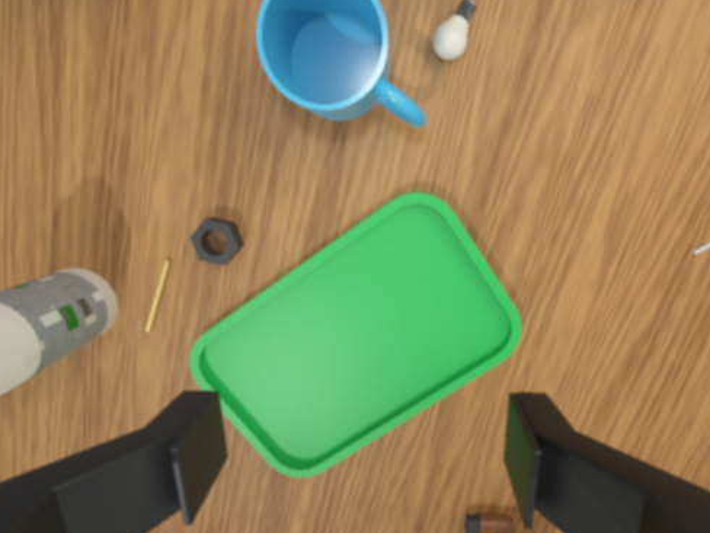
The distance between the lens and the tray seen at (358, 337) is 40.1 cm.
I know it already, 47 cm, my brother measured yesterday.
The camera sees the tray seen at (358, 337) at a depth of 47 cm.
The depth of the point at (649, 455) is 47.7 cm.
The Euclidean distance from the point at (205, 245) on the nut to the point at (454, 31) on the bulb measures 27.8 cm.
